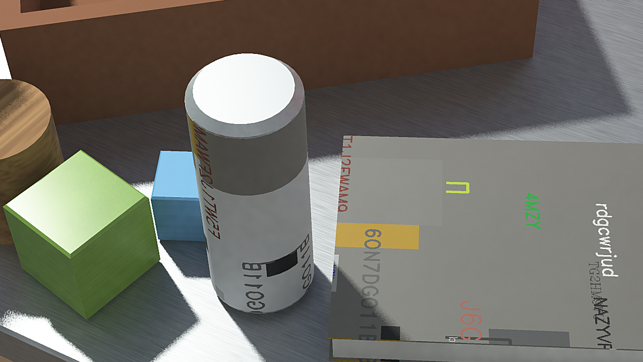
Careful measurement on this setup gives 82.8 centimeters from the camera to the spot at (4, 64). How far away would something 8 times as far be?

662.4 centimeters

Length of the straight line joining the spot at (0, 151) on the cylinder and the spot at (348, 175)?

18.7 centimeters

